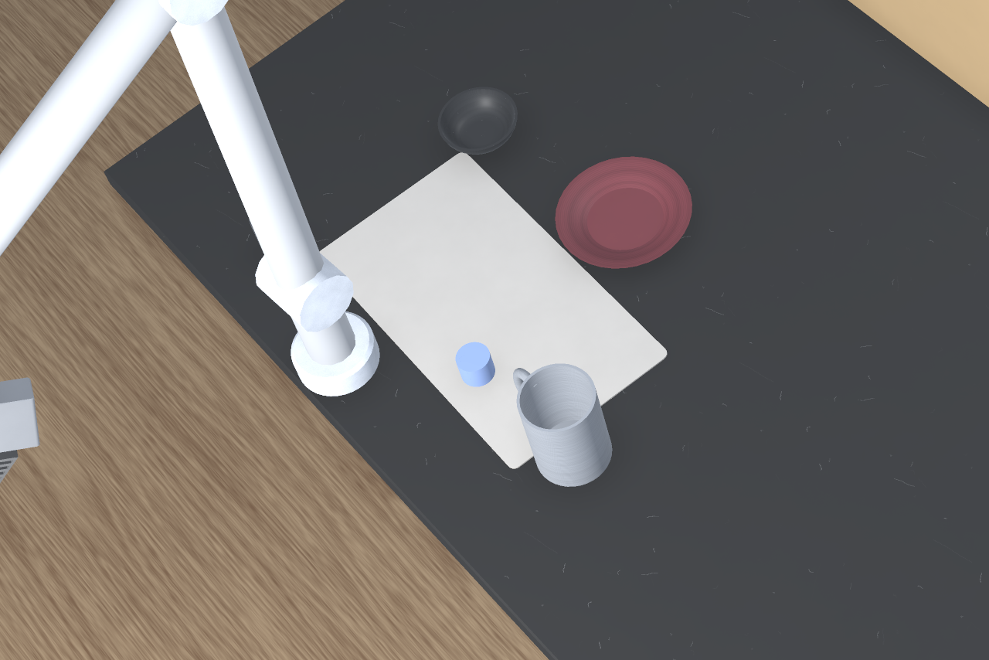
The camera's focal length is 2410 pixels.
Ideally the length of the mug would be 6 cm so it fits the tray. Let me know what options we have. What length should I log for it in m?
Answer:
0.13 m
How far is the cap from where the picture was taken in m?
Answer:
2.46 m
